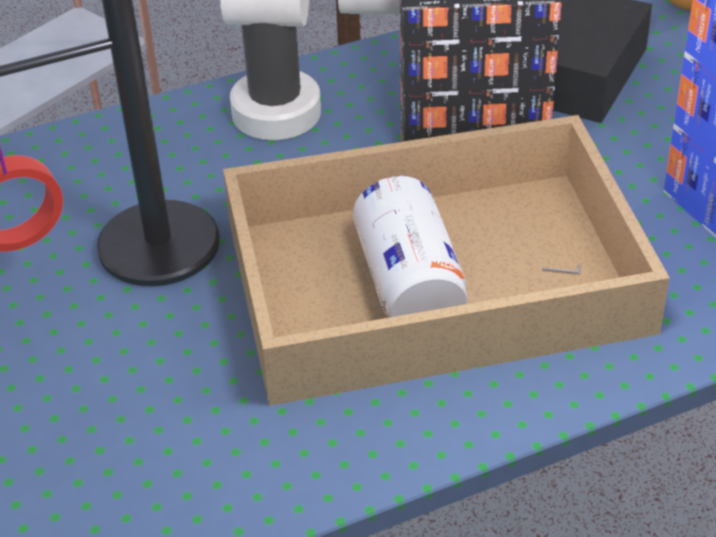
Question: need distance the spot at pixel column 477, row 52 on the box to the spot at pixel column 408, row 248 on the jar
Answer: 25 centimeters

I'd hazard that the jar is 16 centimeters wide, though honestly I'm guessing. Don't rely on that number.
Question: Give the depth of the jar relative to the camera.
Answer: 128 centimeters

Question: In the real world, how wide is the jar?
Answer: 8 centimeters

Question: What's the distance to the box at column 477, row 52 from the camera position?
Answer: 140 centimeters

